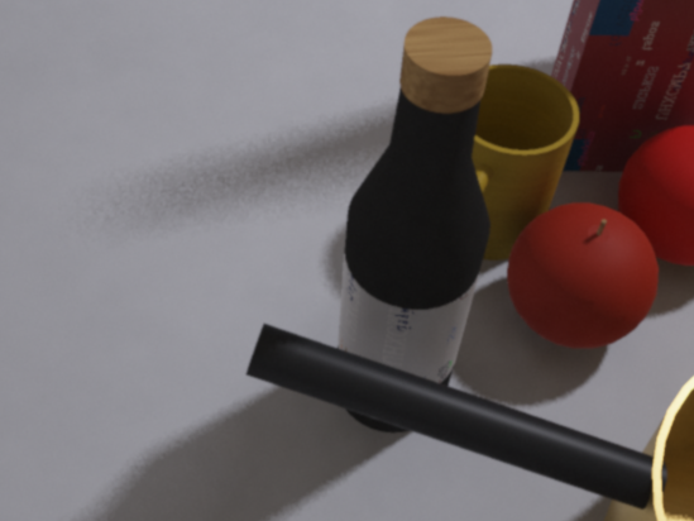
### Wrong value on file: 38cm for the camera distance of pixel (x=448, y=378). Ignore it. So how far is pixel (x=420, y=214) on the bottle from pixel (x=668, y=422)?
About 13.8cm

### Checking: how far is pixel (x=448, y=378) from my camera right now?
About 46cm

